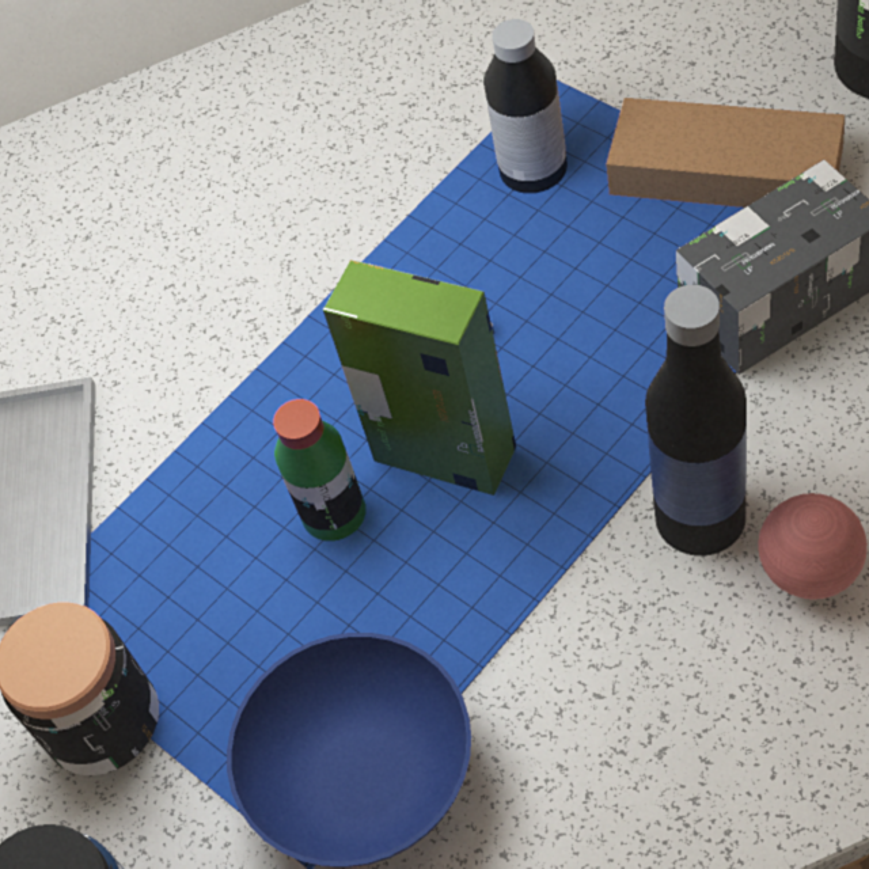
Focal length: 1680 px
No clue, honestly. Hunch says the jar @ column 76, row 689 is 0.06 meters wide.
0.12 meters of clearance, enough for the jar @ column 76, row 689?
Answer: Yes
